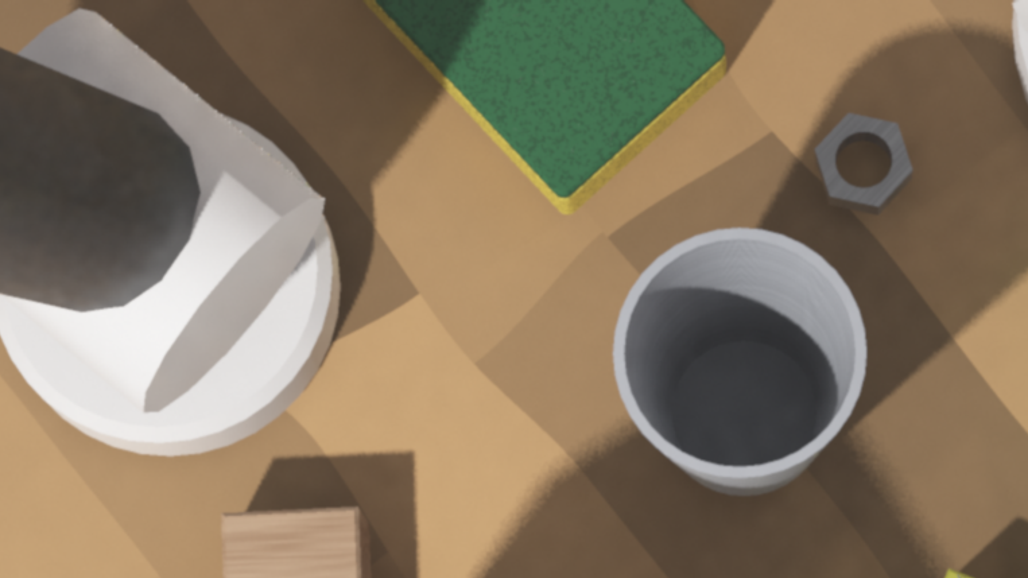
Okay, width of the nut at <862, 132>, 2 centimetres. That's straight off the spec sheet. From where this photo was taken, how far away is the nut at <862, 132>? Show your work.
Physical size = 2.0 cm (your figure)
Edge pixels: (816, 153), (910, 174)
Size in the image = sqrt((910 - 816)^2 + (174 - 153)^2) = 96 px
Focal length: about 5290 px
Depth = focal length * physical size / size in the image = 5290 * 2.0 / 96 = 110.2 cm
